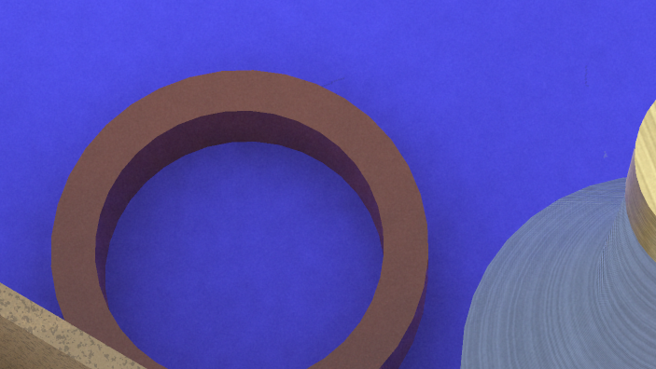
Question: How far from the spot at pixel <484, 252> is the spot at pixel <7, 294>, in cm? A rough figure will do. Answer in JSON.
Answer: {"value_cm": 17}

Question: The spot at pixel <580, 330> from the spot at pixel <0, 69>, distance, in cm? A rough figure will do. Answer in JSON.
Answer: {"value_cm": 31}

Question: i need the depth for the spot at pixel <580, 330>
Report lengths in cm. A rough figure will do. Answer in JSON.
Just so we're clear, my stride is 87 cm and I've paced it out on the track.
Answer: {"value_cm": 44}

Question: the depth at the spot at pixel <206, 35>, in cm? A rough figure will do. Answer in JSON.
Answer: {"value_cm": 71}

